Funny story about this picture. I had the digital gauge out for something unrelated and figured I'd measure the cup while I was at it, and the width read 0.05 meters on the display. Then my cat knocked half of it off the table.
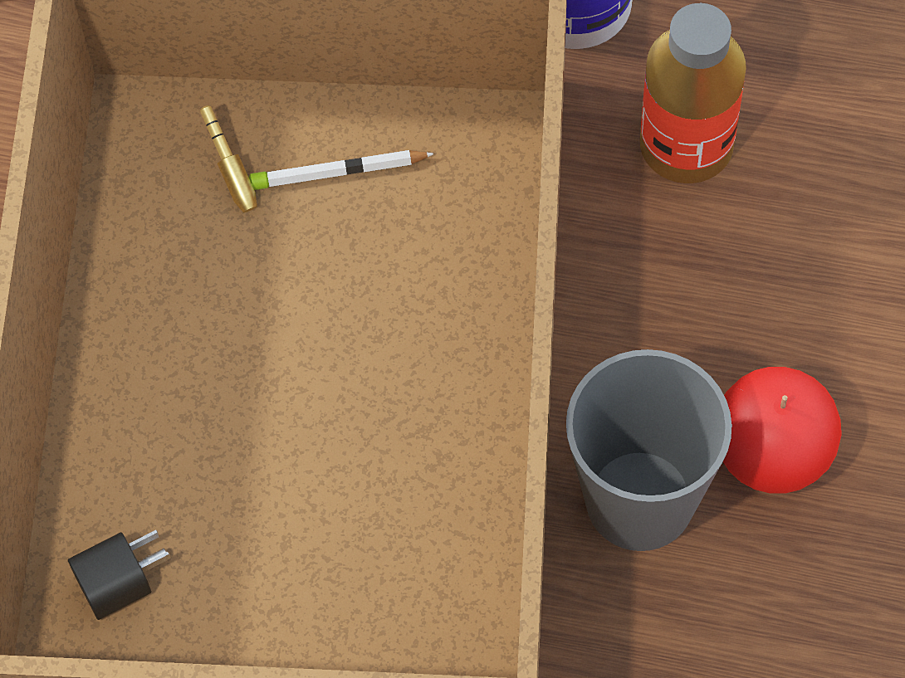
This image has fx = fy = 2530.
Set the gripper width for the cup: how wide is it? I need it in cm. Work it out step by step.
True size ≈ 5.0 cm, as given
No estimate is needed, so the answer is 5.0 cm.
